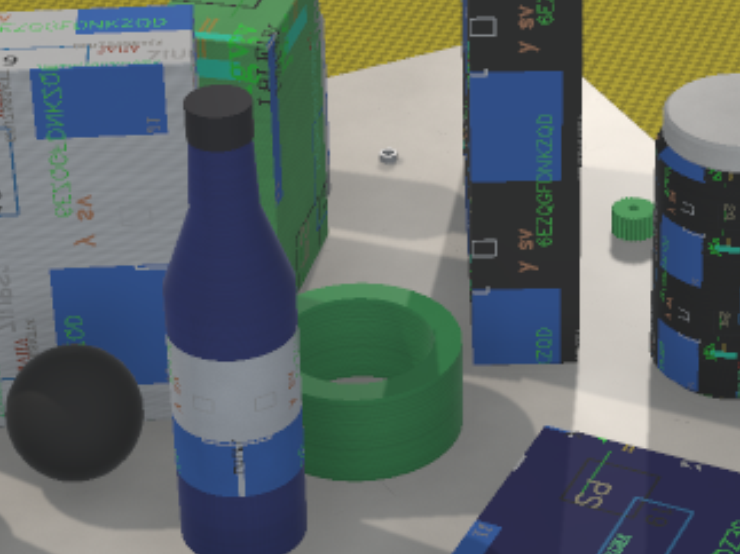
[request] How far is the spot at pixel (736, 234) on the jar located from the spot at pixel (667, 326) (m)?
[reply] 0.07m
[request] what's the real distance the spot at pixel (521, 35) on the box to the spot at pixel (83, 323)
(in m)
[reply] 0.26m
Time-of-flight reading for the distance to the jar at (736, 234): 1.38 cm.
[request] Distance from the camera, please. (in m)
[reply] That 1.38 cm doesn't fit this picture. I'd estimate 1.38m.
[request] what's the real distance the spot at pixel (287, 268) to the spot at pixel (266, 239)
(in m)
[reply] 0.02m
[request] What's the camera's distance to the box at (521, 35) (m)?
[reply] 1.37m
